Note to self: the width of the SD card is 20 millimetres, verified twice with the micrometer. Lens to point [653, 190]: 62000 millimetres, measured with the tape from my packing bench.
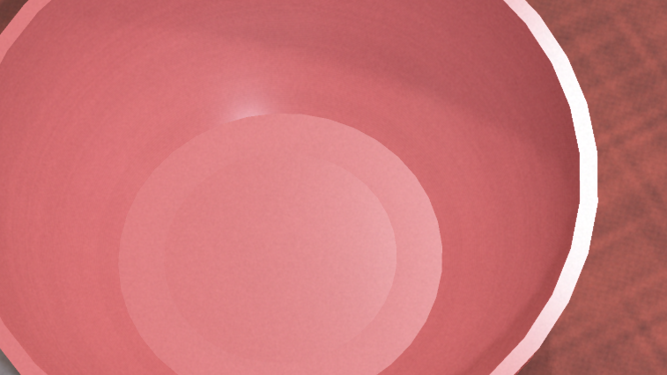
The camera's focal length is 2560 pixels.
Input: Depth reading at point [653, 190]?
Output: That 62000 millimetres doesn't fit this picture. I'd estimate 484 millimetres.
